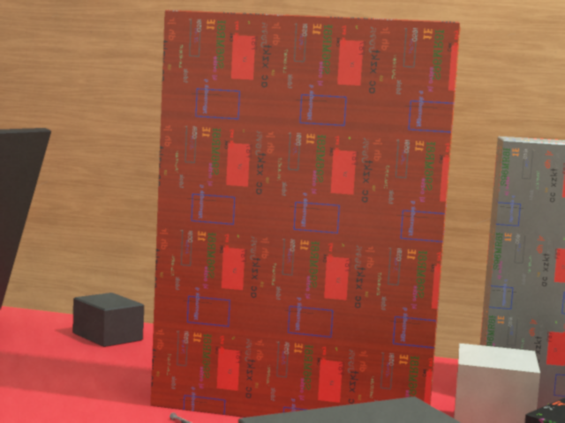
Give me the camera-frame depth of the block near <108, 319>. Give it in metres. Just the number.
0.82
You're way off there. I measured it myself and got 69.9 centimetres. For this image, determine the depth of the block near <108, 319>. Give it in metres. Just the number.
0.699
